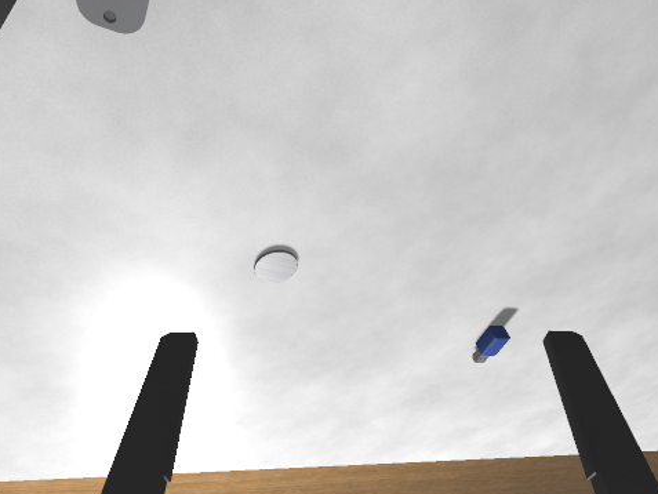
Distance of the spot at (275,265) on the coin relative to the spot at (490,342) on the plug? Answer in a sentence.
The straight-line distance between the spot at (490,342) on the plug and the spot at (275,265) on the coin is 17.8 cm.
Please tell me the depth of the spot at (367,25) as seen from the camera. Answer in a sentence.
The spot at (367,25) sits 19.3 cm from the camera.
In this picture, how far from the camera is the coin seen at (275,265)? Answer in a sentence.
The coin seen at (275,265) sits 26.6 cm from the camera.
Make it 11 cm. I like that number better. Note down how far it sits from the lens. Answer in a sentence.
The camera is separated from the coin seen at (275,265) by 26.6 cm.
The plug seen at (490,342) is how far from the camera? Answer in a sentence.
The depth at the plug seen at (490,342) is 35.6 cm.
